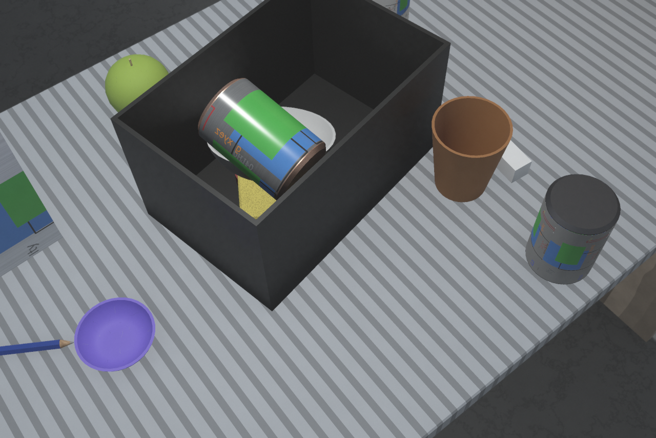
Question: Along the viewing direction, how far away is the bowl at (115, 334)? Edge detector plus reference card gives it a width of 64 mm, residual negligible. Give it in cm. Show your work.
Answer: True size ≈ 6.4 cm, as given
Endpoints: (75, 334), (154, 334)
Size in pixels = 154 − 75 = 79 px
Focal length ≈ 750 px
Distance = focal length × true size / size in pixels = 750 × 6.4 / 79 = 60.8 cm
